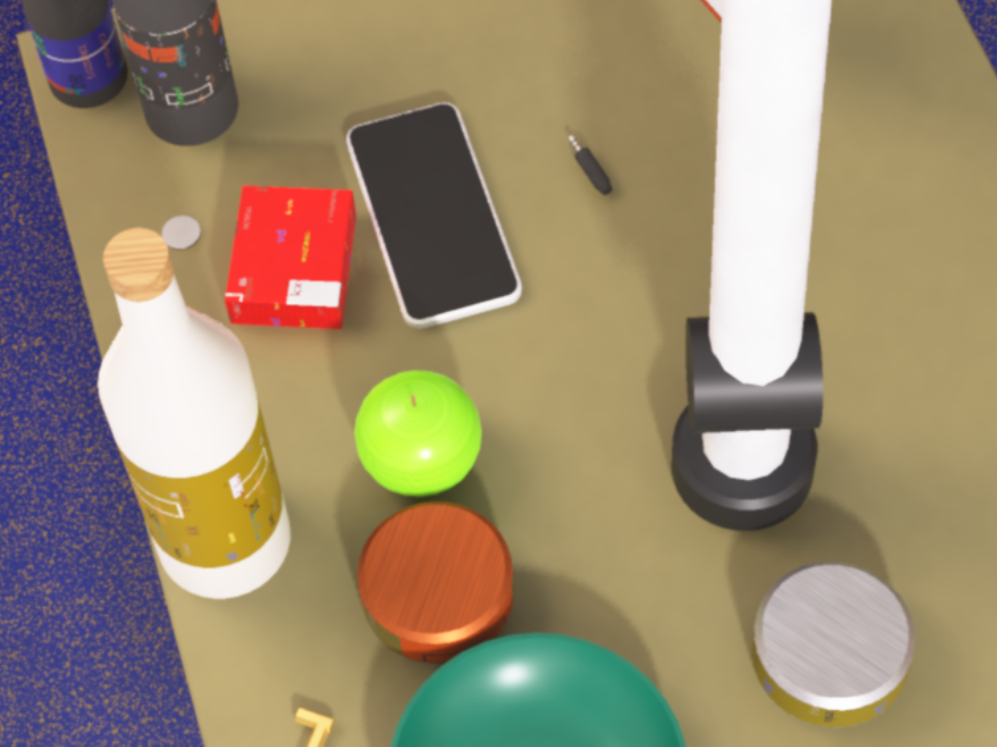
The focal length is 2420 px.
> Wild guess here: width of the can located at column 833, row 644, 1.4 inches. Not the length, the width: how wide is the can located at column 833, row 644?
~3.3 inches
